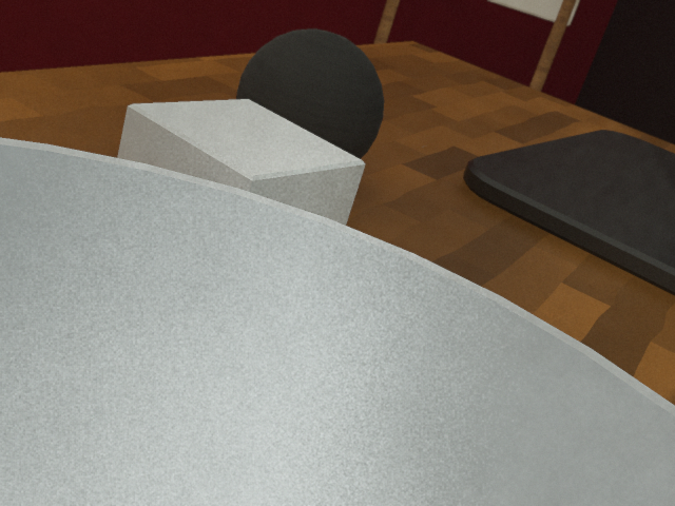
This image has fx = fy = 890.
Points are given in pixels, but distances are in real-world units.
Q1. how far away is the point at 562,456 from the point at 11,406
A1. Approx. 8.9 cm.

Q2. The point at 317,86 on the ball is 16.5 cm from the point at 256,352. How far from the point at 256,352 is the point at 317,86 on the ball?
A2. 16.5 cm.

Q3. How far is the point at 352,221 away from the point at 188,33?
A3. Approx. 250.5 cm.

